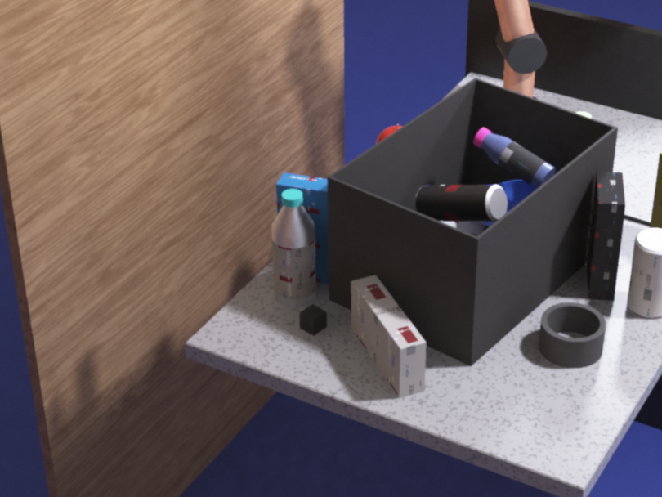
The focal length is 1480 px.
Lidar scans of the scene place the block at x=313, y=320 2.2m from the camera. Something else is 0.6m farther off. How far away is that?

2.8m

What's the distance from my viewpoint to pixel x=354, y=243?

2.19m

